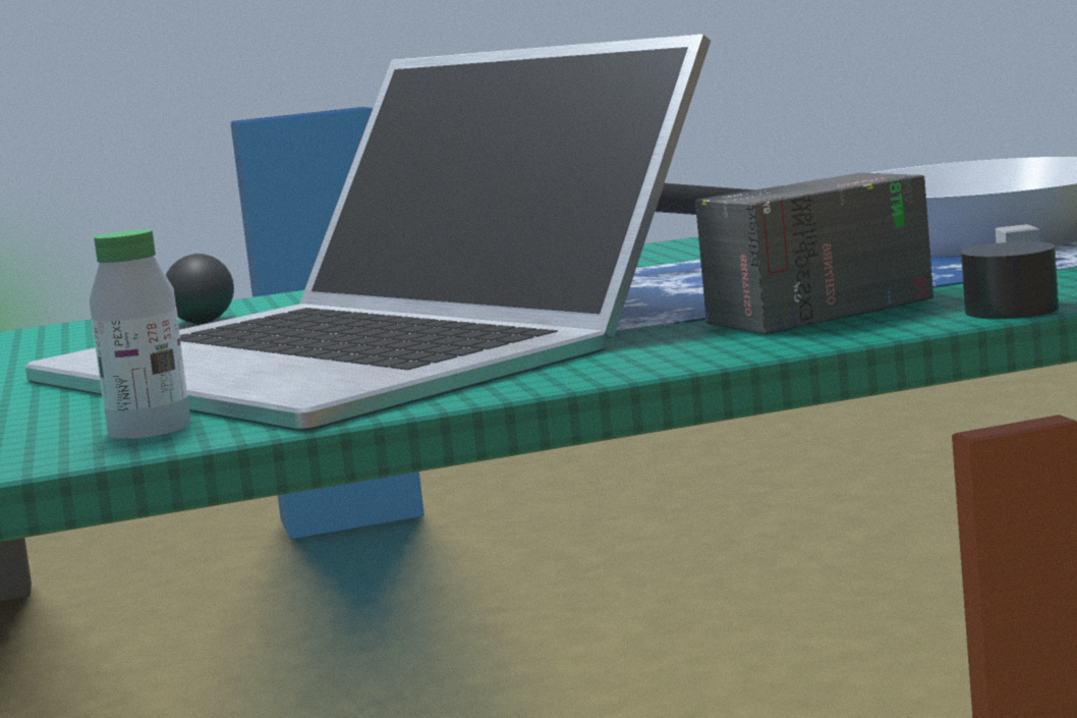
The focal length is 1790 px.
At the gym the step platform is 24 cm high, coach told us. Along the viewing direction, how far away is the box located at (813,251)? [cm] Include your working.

Actual span ≈ 8.6 cm
Edge pixels: (804, 181), (827, 320)
Span in the image = √((827 - 804)² + (320 - 181)²) = 141 px
Depth = focal length · actual span / span in the image = 1790 · 8.6 / 141 = 109.2 cm
